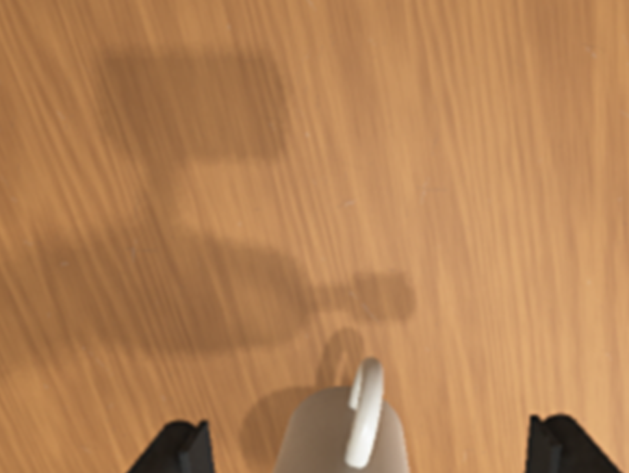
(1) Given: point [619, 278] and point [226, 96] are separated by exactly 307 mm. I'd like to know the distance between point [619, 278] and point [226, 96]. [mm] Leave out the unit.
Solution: 307
